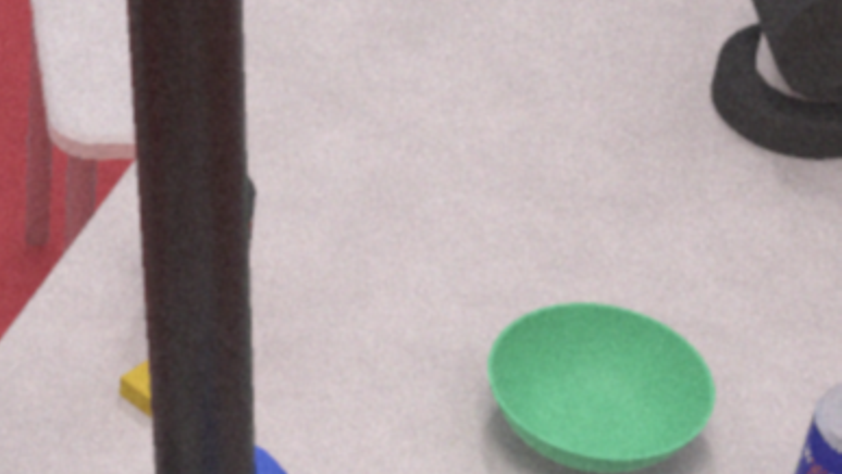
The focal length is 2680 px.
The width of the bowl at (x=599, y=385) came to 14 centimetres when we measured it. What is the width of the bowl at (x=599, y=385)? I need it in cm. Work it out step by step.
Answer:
Actual size ≈ 14.0 cm (from the question)
There's nothing to calculate: the width is 14.0 cm.
